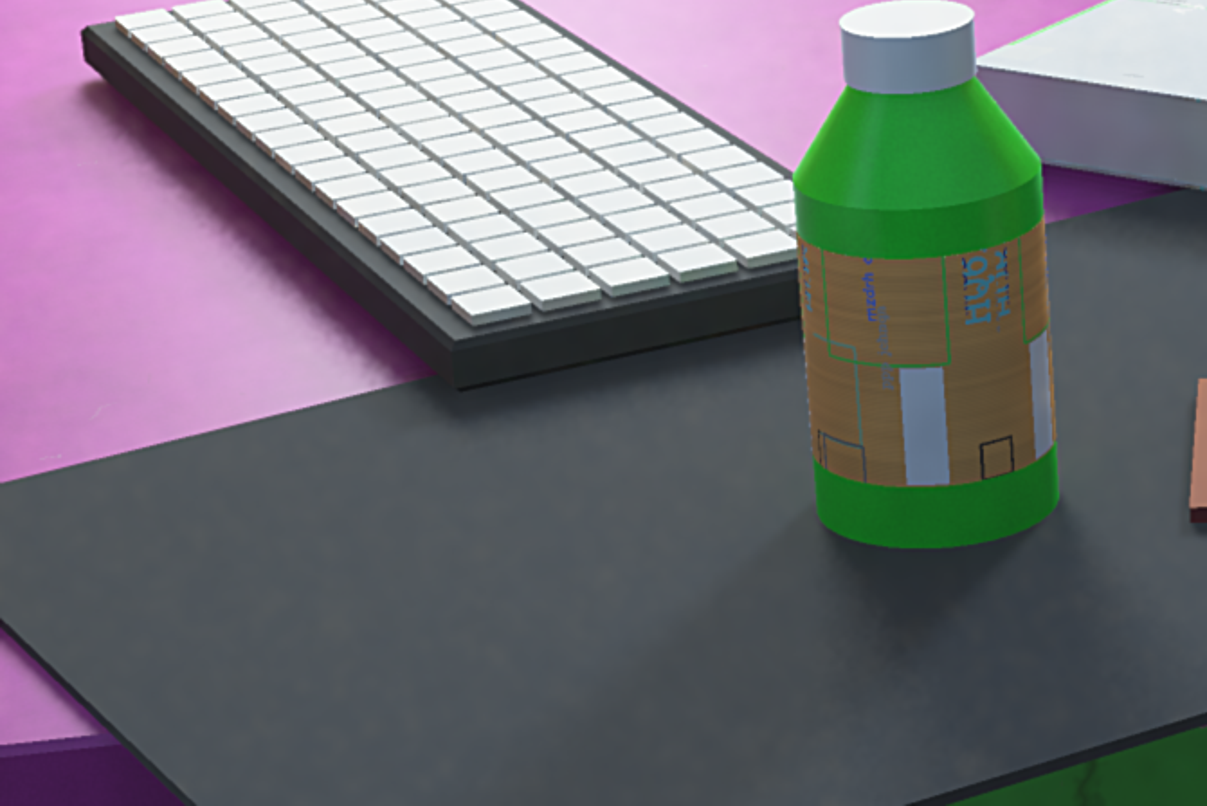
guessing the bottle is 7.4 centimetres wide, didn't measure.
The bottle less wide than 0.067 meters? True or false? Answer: true
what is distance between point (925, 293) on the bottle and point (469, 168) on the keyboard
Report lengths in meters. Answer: 0.288 meters
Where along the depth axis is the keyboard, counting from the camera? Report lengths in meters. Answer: 1.252 meters
